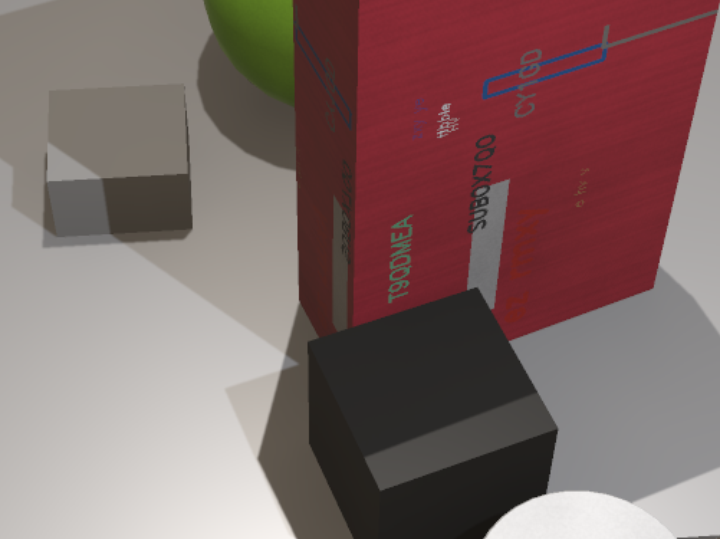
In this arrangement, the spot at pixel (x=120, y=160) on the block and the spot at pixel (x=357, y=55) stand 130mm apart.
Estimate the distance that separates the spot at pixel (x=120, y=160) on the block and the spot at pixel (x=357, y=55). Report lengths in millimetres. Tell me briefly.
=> According to the information above, 130mm.
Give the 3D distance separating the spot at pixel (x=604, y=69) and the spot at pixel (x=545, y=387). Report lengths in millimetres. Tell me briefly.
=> It comes to 96mm.
